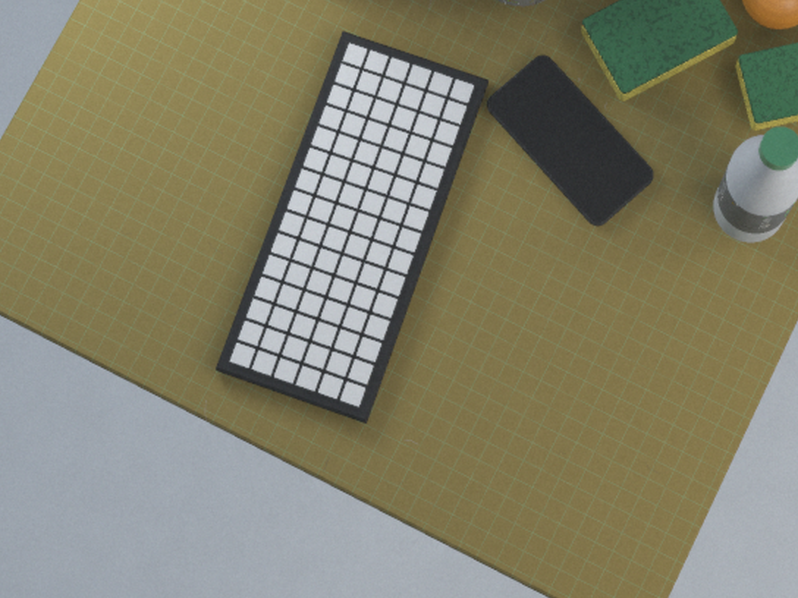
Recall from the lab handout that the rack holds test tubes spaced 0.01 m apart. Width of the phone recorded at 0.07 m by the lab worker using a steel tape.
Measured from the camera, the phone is 2.16 m away.
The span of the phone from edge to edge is 0.07 m.
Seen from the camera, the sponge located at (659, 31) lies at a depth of 2.16 m.
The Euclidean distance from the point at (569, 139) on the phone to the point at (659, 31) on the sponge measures 0.12 m.
